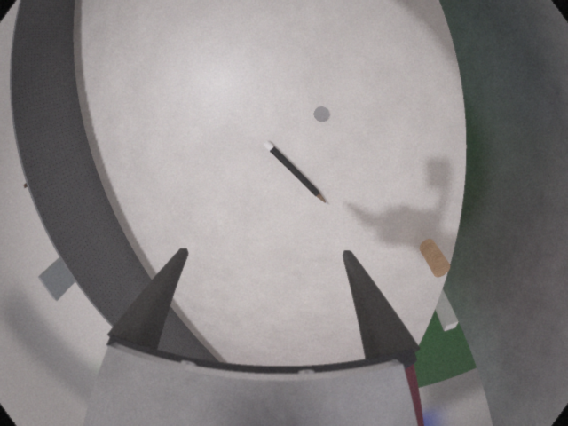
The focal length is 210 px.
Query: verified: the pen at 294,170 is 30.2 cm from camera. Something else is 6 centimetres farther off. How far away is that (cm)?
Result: 36.2 centimetres.
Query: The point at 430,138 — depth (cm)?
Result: 25.4 centimetres.
